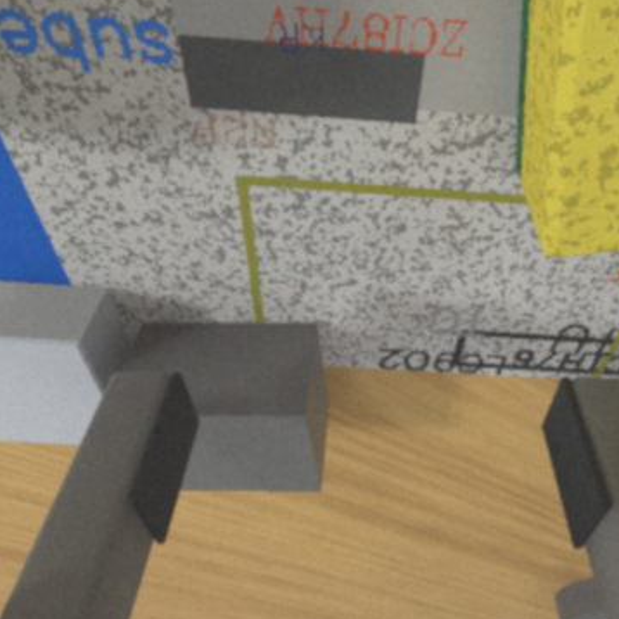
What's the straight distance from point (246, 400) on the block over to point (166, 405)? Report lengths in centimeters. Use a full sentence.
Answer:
Measured in 3D, the distance from point (246, 400) on the block to point (166, 405) is 3.4 cm.
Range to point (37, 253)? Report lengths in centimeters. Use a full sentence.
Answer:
The camera sees point (37, 253) at a depth of 14.6 cm.
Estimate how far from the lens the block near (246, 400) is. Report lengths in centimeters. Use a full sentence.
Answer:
Relative to the camera, the block near (246, 400) sits at a depth of 13.8 cm.
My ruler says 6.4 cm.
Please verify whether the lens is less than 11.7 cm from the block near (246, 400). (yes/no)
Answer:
Yes.
